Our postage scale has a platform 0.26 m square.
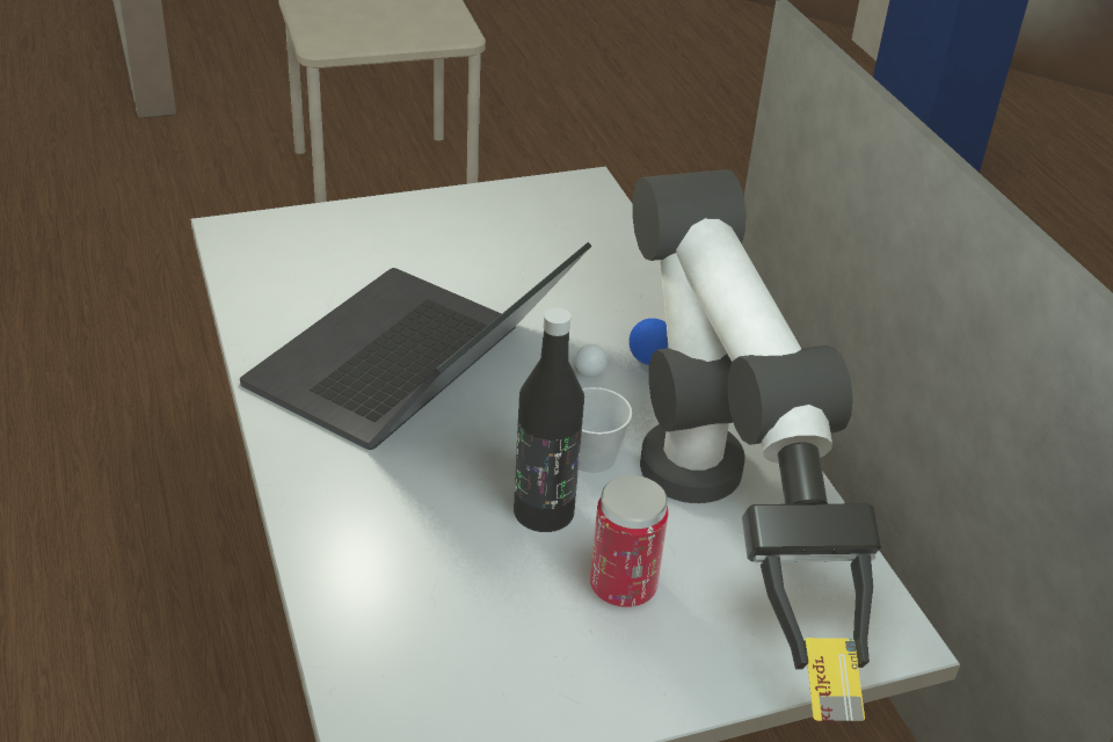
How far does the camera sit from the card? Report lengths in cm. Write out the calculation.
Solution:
Actual size ≈ 8.5 cm
Opposite edges: (830, 637), (839, 720)
Size in pixels = √((839 − 830)² + (720 − 637)²) = 83 px
Focal length ≈ 1350 px
Distance = focal length × actual size / size in pixels = 1350 × 8.5 / 83 = 138.3 cm
